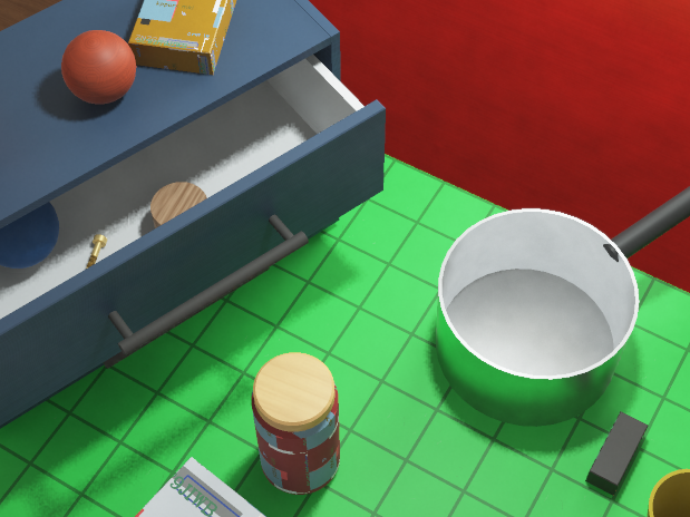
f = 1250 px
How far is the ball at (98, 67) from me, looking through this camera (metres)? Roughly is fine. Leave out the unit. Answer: 0.93
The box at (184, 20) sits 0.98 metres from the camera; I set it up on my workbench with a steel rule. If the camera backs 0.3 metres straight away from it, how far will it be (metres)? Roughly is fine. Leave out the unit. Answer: 1.28
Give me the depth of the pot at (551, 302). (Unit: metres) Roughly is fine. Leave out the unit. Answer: 1.16
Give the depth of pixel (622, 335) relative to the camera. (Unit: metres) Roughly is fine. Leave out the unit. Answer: 1.09
